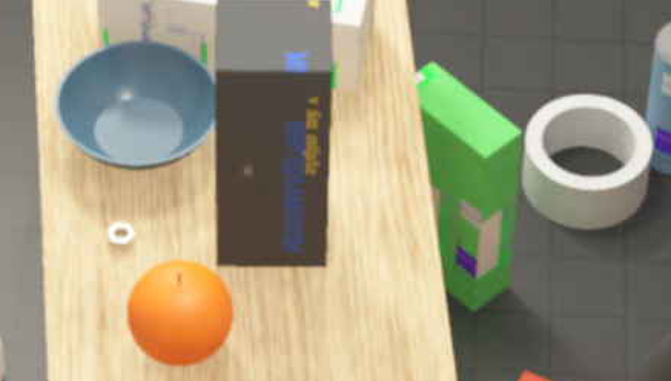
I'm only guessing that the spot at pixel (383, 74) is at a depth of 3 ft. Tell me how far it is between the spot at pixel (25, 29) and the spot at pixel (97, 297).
About 2 ft.

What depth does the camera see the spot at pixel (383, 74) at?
About 8 ft.

